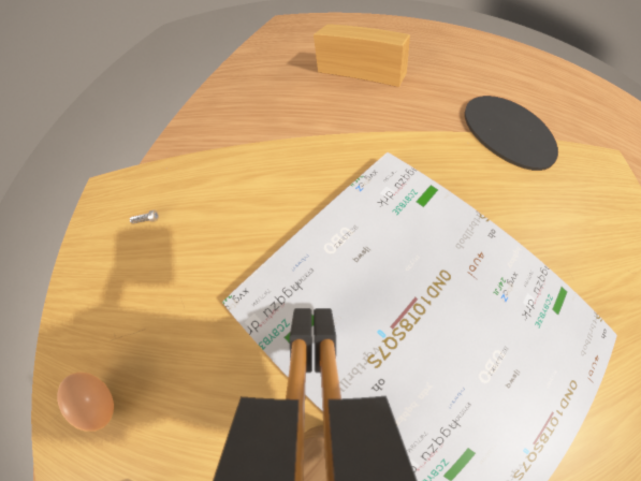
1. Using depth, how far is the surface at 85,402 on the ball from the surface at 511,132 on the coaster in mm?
approx 375mm
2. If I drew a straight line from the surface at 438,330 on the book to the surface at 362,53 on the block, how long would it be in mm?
About 249mm.
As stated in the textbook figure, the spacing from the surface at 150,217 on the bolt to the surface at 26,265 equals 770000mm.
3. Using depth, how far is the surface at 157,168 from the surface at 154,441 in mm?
I get 224mm.
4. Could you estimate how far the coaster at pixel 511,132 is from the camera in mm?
199mm or so.
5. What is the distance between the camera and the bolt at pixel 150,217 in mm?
Depth: 187mm.
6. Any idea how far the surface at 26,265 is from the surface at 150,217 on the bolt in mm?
It looks closer to 2448mm, so I'd double-check that 770000mm.
